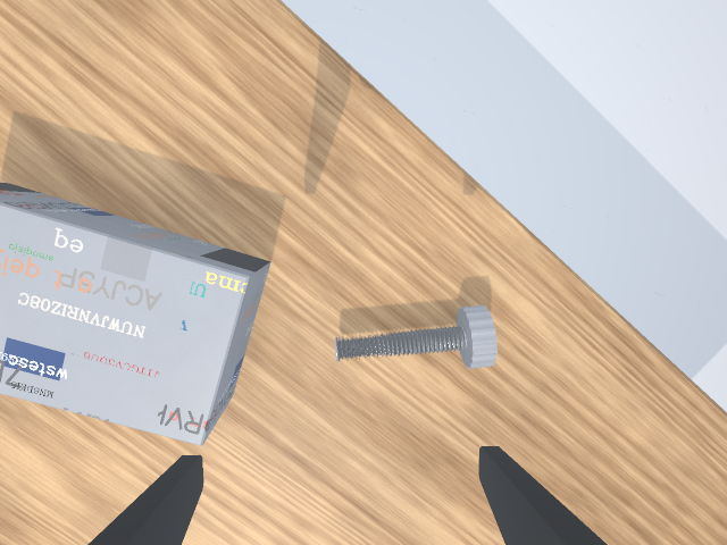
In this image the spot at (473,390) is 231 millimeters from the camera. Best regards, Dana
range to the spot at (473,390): 231 millimeters
